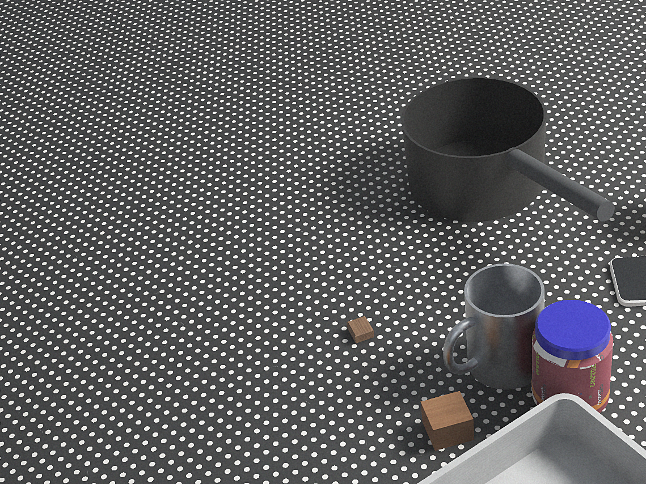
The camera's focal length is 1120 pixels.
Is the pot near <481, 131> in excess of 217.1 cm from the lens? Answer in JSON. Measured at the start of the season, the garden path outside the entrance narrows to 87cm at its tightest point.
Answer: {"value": false}
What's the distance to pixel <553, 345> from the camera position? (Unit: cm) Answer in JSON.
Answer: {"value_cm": 101.4}
